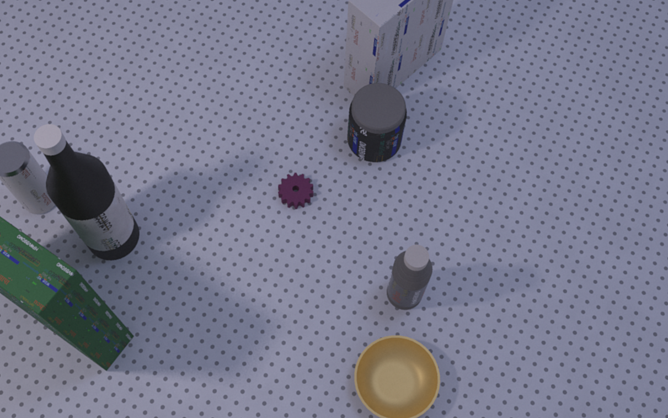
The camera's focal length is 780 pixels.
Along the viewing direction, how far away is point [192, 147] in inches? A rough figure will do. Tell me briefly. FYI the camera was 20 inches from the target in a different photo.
That's 47 inches.
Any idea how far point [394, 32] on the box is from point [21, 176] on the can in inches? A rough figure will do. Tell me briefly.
I get 21 inches.
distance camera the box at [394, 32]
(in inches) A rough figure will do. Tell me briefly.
The depth is 42 inches.
